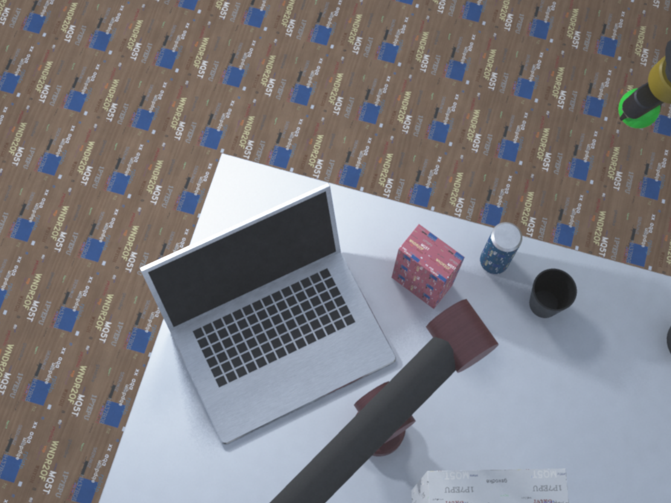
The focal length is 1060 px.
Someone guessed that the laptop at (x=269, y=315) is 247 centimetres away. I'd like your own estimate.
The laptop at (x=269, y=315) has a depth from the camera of 187 centimetres.
